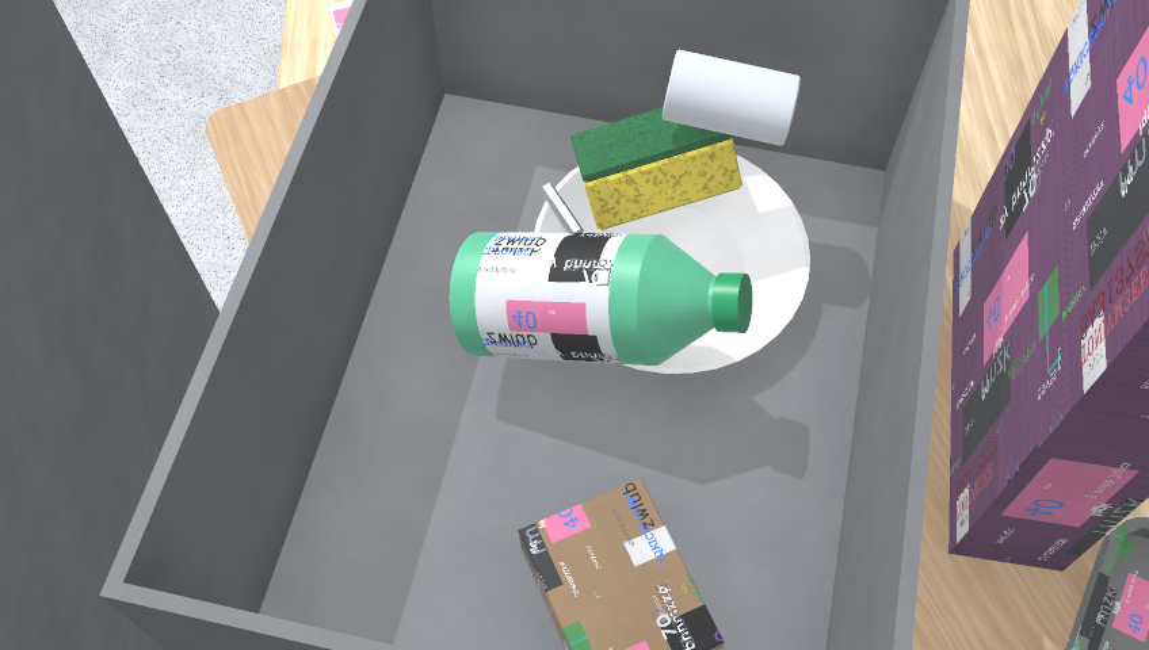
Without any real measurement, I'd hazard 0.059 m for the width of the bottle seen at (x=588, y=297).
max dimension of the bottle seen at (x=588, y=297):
0.155 m.
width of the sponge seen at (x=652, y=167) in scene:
0.084 m.
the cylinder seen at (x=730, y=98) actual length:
0.066 m.
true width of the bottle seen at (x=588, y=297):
0.066 m.
